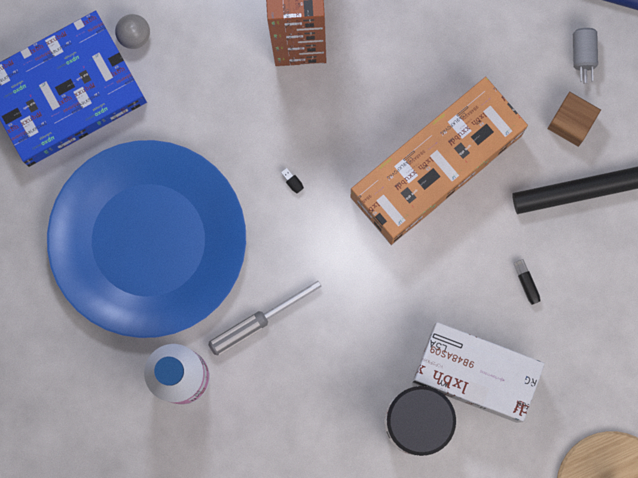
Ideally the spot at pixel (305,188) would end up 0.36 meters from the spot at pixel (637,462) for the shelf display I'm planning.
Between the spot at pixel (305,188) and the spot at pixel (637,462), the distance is 0.48 meters.
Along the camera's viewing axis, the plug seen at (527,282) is 1.95 meters out.
